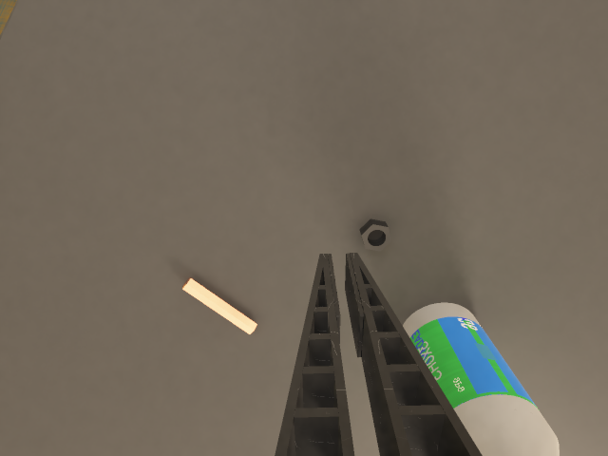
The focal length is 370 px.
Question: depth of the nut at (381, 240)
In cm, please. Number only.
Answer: 21.7

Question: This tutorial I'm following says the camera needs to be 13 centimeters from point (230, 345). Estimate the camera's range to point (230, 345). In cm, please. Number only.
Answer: 25.5

